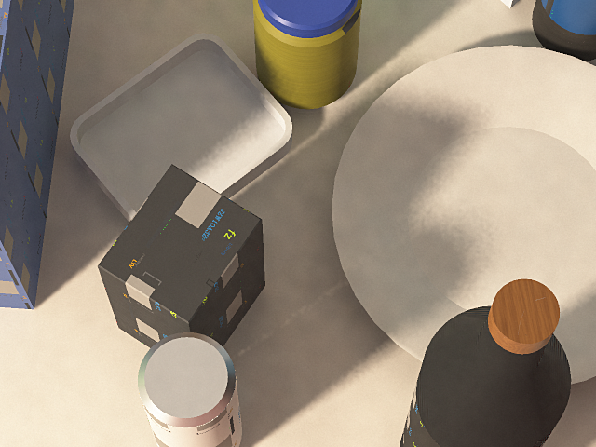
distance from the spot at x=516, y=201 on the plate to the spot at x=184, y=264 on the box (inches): 9.9
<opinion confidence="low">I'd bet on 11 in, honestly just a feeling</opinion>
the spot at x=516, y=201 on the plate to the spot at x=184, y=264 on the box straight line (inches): 9.9
